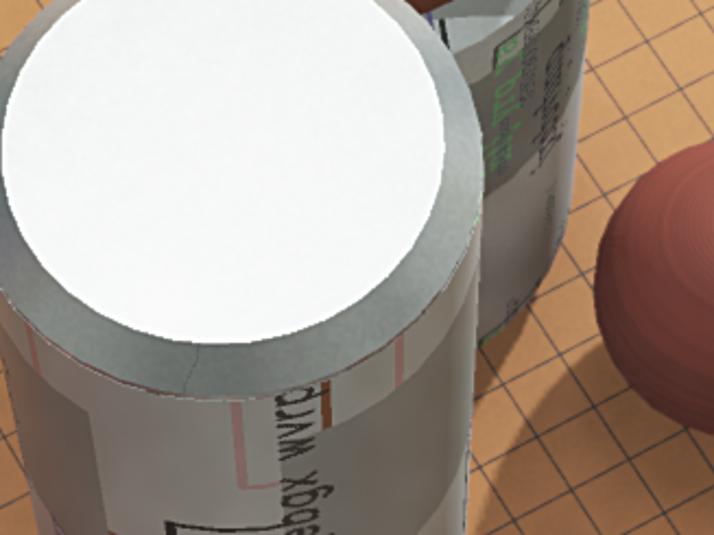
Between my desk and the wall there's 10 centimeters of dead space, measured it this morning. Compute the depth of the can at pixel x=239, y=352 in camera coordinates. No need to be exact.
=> The depth is 38 centimeters.
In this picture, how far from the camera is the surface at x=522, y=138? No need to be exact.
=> It's 48 centimeters away.
